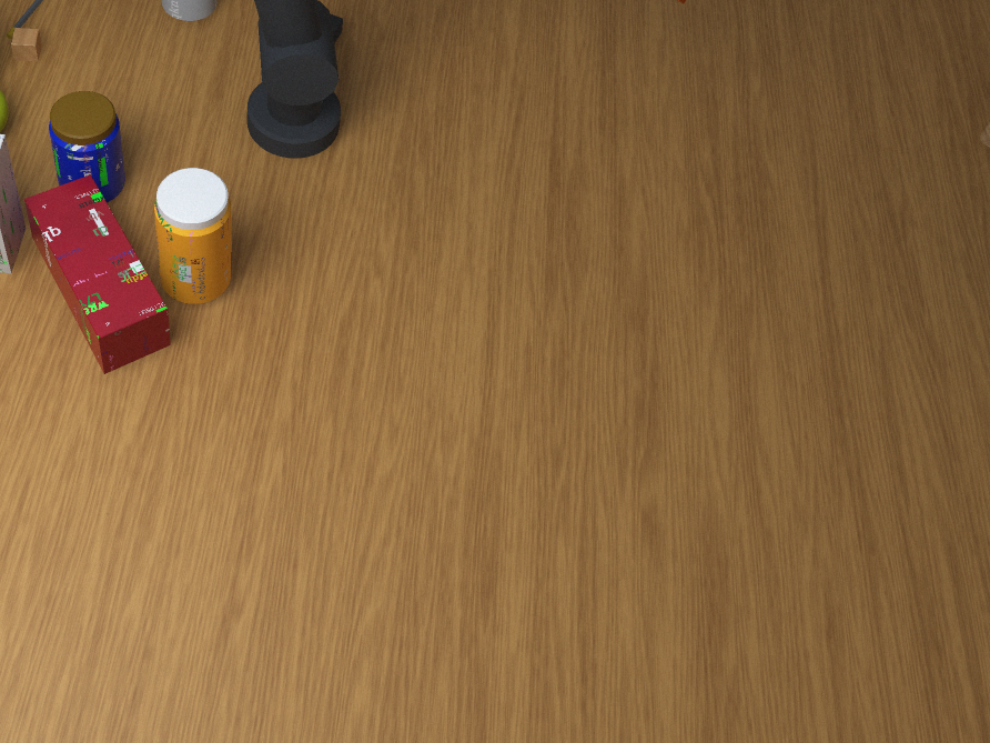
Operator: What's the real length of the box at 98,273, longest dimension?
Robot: ~0.2 m
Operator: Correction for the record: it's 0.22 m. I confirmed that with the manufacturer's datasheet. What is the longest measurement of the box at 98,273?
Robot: 0.22 m
